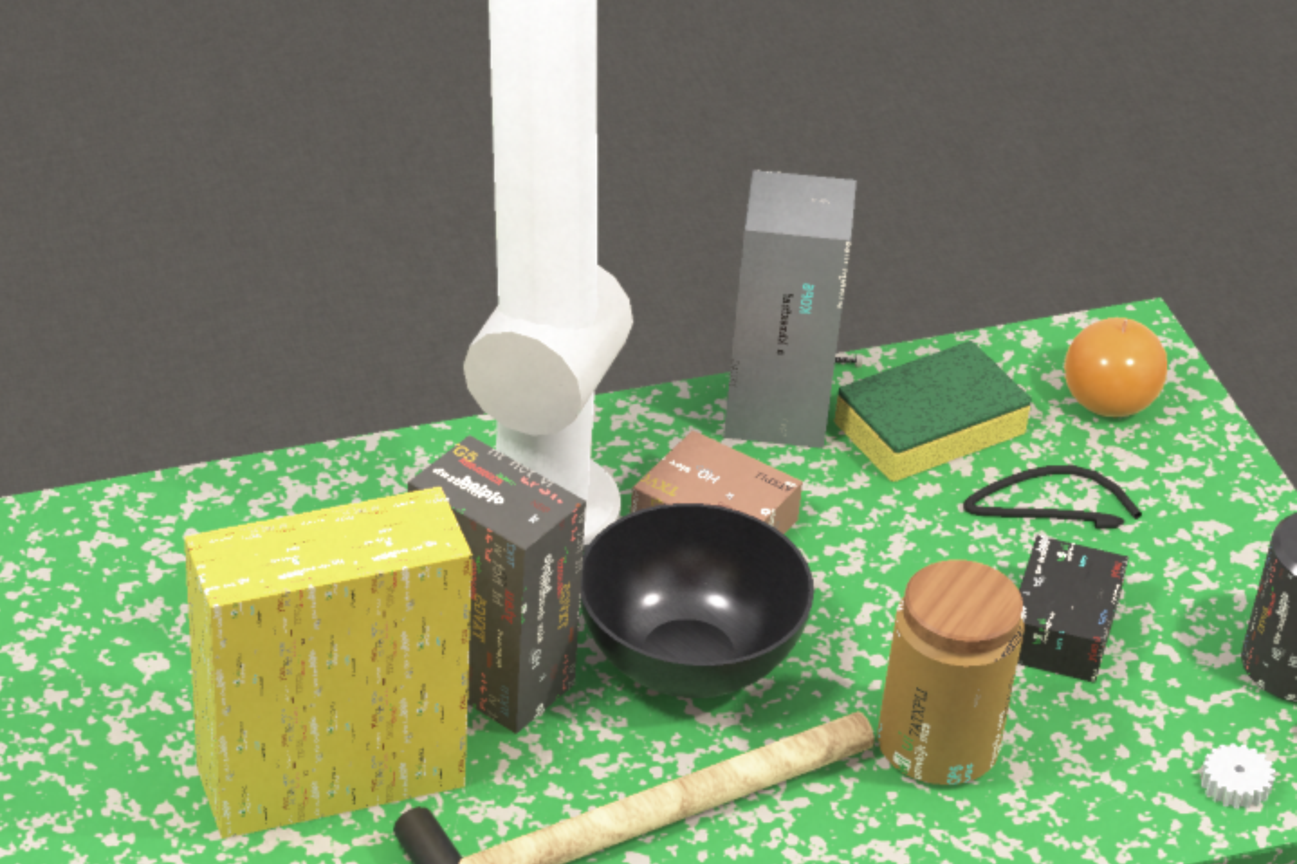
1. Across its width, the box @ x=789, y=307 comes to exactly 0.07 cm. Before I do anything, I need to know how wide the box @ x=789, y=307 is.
It looks closer to 0.07 m, so I'd double-check that 0.07 cm.
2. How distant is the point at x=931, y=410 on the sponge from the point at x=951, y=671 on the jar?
0.34 m
